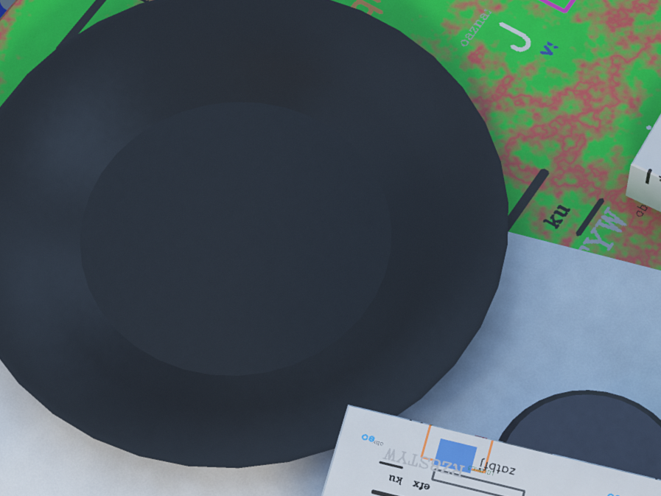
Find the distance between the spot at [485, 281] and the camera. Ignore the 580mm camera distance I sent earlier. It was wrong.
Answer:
Around 1077mm
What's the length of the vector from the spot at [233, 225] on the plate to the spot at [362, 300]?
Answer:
Around 71mm
